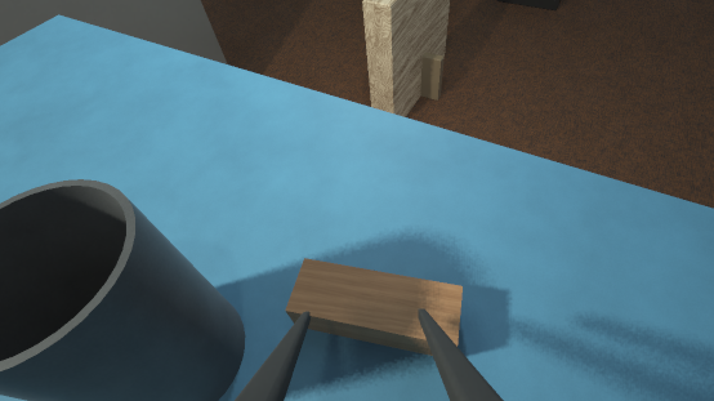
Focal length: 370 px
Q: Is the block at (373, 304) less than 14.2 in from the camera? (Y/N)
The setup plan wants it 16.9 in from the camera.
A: Y
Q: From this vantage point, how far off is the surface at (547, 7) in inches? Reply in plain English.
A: The surface at (547, 7) sits 84.3 in from the camera.
